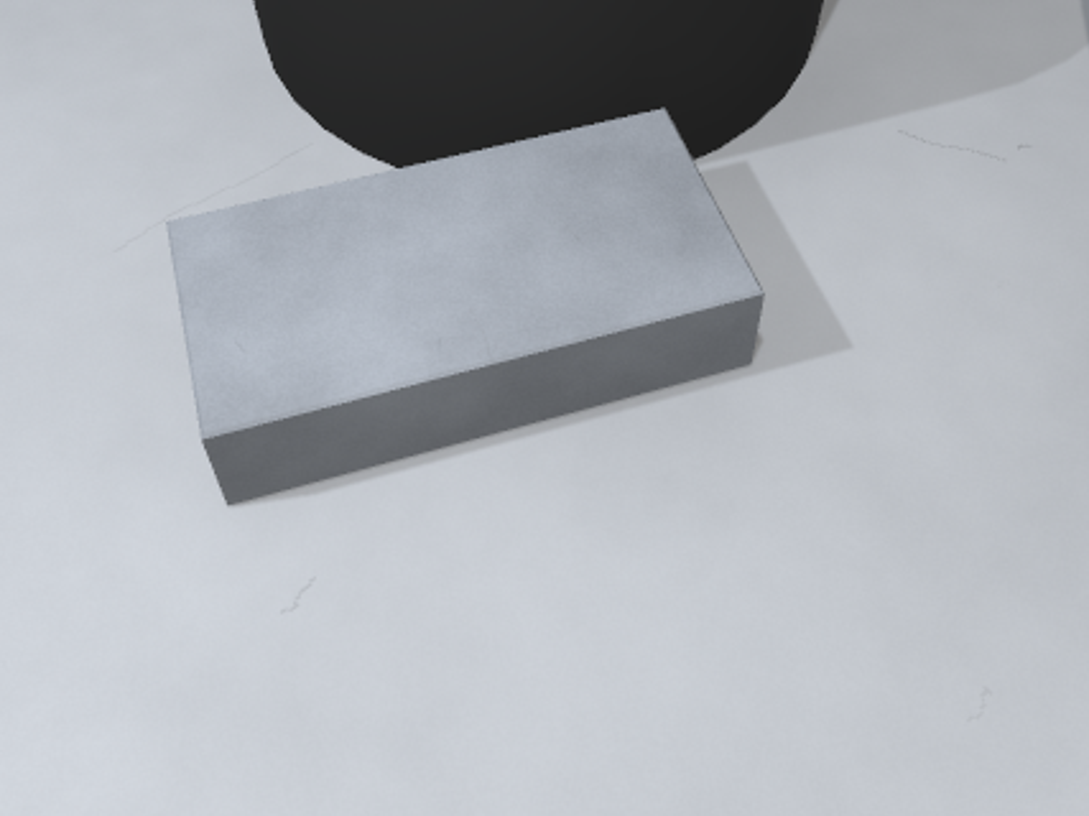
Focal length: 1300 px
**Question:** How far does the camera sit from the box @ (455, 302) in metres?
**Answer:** approx. 0.277m

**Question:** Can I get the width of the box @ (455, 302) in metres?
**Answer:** approx. 0.065m

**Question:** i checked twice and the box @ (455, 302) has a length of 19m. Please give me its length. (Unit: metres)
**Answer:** I think there's been a mix-up: it looks like 0.12m, not 19m.

